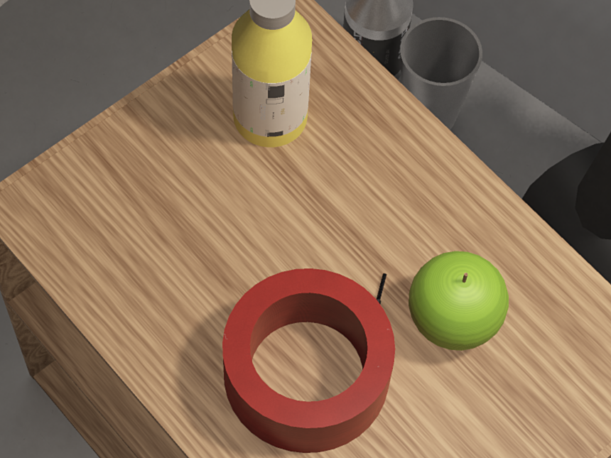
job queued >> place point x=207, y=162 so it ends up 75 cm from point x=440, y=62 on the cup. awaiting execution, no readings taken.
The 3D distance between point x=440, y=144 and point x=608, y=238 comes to 20.1 cm.
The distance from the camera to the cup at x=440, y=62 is 147.7 cm.
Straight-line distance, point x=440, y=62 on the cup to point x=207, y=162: 43.9 cm.
